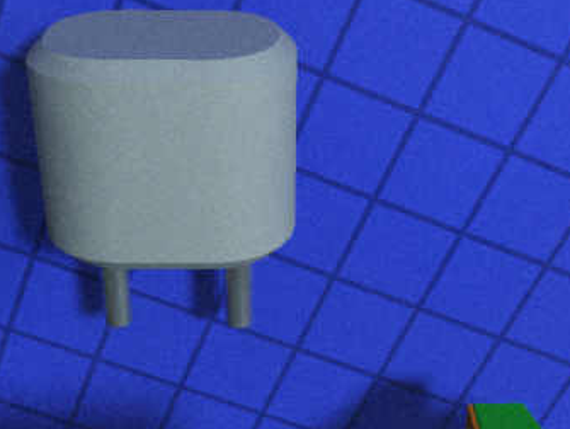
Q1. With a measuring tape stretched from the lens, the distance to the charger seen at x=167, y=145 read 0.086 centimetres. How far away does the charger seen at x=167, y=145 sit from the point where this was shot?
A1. Roughly 13.5 centimetres. The 0.086 centimetres figure must have the wrong number or unit.

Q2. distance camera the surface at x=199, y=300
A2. 17.6 centimetres.

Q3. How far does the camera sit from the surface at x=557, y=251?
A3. 17.1 centimetres.

